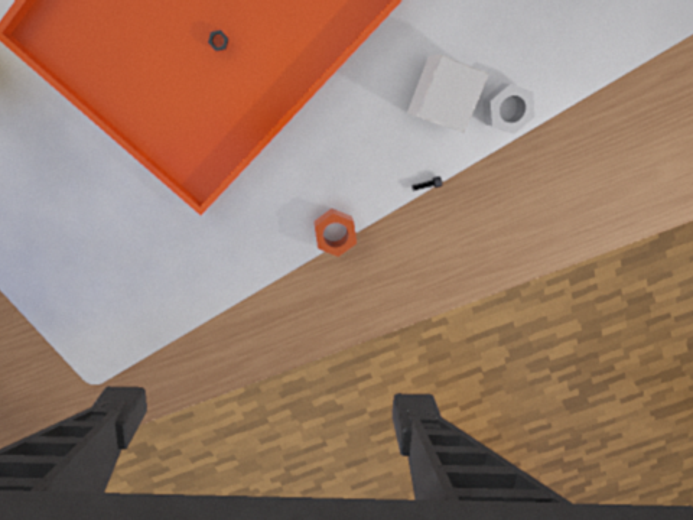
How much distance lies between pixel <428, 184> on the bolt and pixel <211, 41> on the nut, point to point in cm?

Estimated: 19.4 centimetres.

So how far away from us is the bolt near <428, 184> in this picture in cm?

The bolt near <428, 184> sits about 40.9 centimetres away.

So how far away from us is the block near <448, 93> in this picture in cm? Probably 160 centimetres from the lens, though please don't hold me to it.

I'd estimate 35.9 centimetres.

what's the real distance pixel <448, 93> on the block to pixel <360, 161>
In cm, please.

approx 8.5 centimetres

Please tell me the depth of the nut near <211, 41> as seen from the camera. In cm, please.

About 35.5 centimetres.

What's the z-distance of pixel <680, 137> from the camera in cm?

Approximately 42.5 centimetres.

